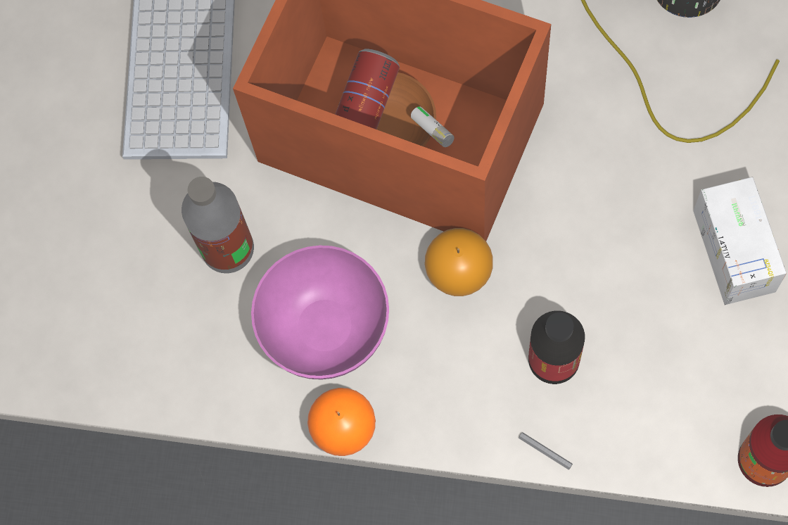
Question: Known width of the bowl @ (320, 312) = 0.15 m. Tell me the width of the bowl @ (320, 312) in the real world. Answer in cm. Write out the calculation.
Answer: True span ≈ 15.0 cm (from the question)
So the width is 15.0 cm.
